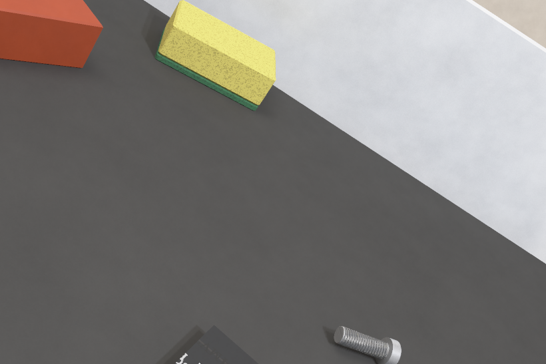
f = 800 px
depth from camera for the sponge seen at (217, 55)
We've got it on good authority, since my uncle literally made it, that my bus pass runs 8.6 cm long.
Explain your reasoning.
Physical size: about 10.8 cm
Edge pixels: (165, 27), (272, 85)
Apparent size = sqrt((272 - 165)^2 + (85 - 27)^2) = 122 px
Depth = focal length * physical size / apparent size = 800 * 10.8 / 122 = 70.8 cm
